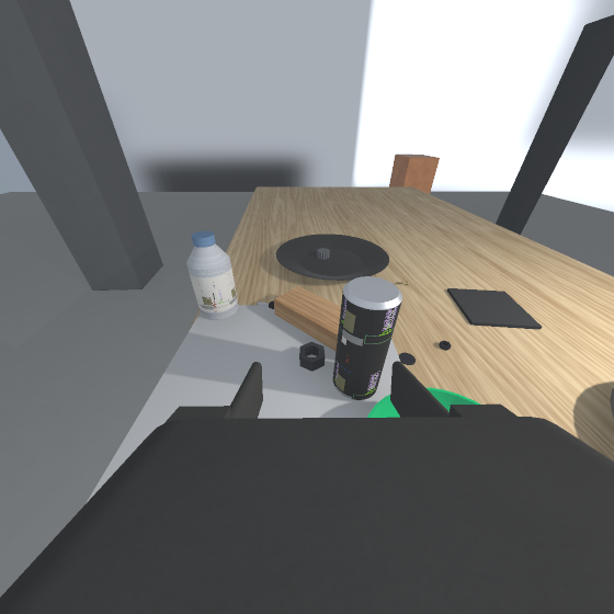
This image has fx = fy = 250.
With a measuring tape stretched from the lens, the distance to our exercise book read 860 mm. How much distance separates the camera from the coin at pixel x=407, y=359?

Approx. 335 mm

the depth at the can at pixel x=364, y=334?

Approx. 222 mm

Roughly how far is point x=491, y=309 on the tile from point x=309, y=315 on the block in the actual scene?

Approx. 317 mm

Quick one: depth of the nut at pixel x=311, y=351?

Approx. 335 mm

